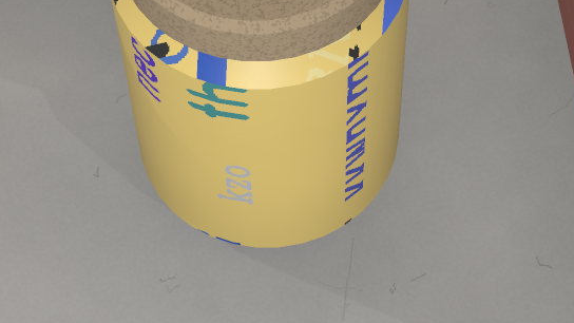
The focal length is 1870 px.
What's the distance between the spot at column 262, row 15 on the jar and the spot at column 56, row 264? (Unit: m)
about 0.12 m

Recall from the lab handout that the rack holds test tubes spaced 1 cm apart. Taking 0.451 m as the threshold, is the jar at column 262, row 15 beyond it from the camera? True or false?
false

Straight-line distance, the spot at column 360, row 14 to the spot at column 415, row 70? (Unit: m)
about 0.108 m

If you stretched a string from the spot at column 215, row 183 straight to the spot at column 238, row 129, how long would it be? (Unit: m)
about 0.031 m

